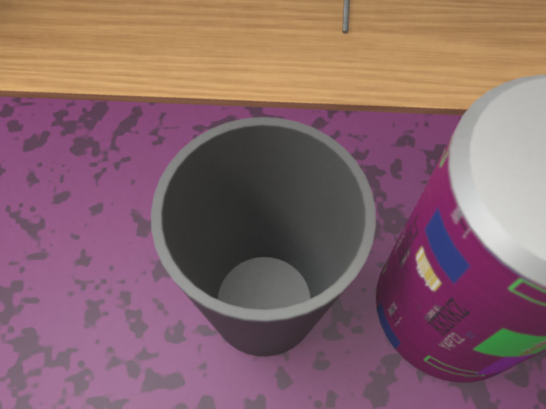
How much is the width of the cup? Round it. Looks like 7 centimeters.
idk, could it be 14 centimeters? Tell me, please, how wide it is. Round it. It measures about 7 centimeters.
